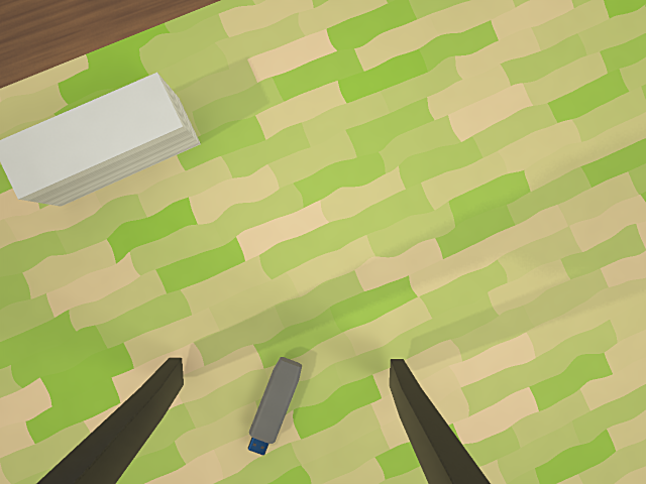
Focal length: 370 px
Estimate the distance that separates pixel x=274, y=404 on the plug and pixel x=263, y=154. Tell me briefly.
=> It comes to 11.2 cm.
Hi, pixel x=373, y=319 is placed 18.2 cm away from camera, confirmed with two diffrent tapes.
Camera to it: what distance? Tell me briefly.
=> That's 18.2 cm.
